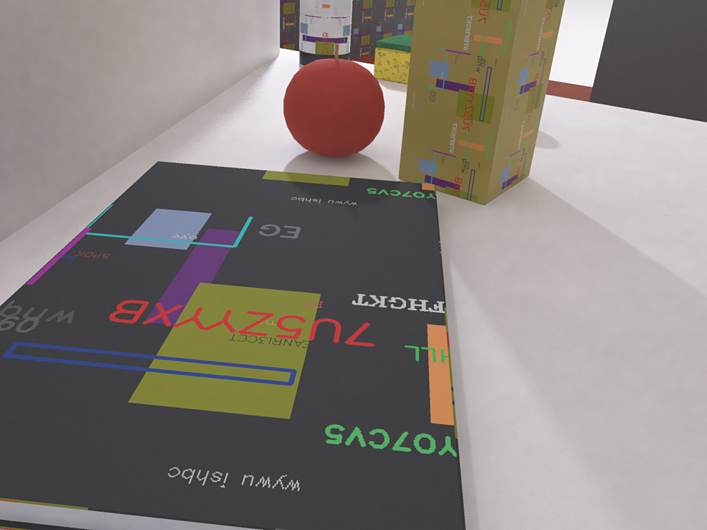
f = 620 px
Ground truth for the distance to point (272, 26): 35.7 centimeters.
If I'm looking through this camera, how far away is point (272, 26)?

35.7 centimeters.

